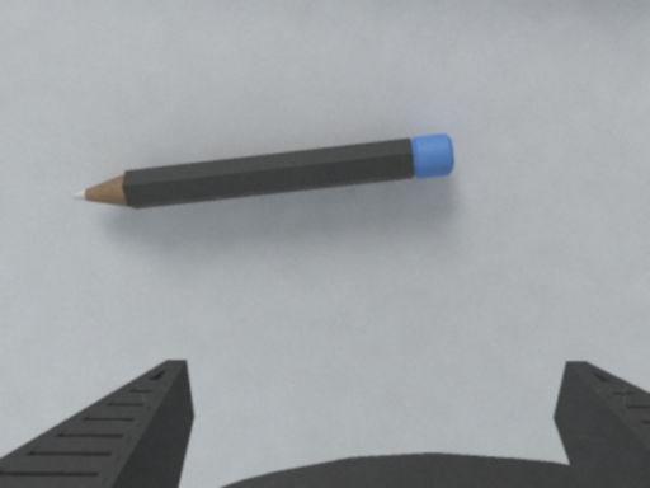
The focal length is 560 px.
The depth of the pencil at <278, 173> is 12 cm.
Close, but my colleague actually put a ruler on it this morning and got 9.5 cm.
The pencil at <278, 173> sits 9.5 cm from the camera.
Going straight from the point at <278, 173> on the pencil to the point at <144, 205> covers 2.5 cm.
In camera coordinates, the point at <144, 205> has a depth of 9.9 cm.
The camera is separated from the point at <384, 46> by 9.3 cm.
